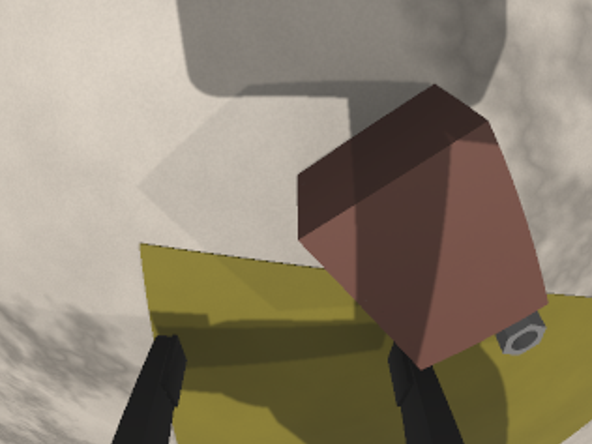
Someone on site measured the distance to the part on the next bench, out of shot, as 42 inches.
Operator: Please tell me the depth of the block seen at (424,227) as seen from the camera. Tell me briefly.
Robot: 2.3 inches.
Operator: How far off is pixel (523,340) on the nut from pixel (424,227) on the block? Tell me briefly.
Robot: Approximately 3.6 inches.
